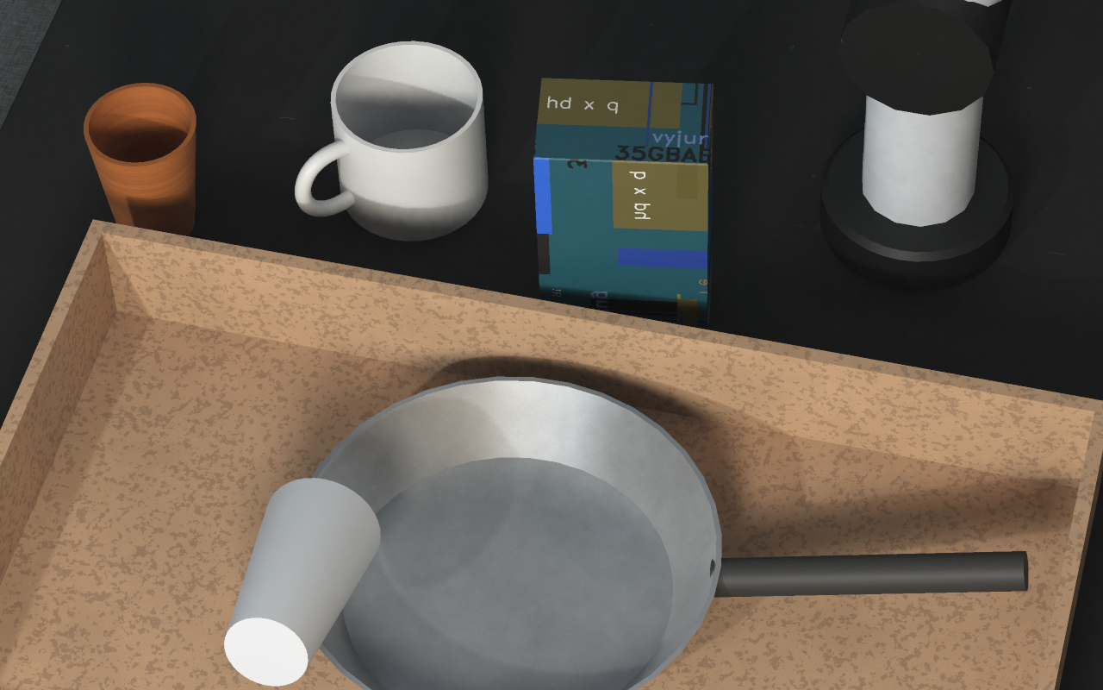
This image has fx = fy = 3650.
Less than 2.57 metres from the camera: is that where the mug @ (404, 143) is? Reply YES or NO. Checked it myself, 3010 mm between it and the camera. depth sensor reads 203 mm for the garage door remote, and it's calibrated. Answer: NO
